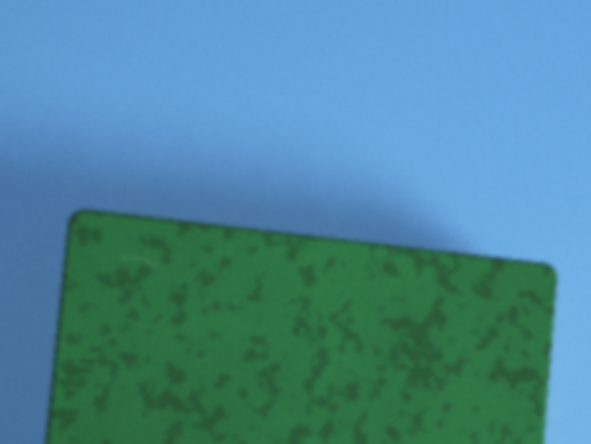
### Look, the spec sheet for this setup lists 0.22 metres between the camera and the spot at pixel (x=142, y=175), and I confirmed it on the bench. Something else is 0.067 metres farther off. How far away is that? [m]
0.287 metres

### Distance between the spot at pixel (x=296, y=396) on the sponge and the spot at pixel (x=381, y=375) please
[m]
0.018 metres

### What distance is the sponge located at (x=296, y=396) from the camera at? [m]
0.191 metres

